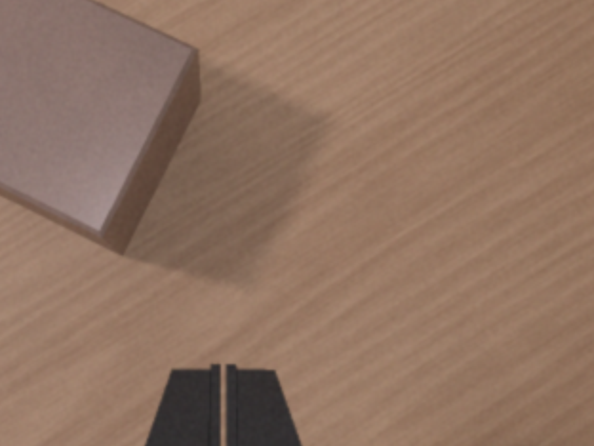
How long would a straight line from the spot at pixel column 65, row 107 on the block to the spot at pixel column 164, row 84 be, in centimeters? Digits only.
2.1
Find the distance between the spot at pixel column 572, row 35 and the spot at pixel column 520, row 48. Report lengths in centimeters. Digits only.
1.4
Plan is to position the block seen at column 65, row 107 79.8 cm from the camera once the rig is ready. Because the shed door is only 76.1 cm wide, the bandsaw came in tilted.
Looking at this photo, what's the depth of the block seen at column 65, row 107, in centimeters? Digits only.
18.4
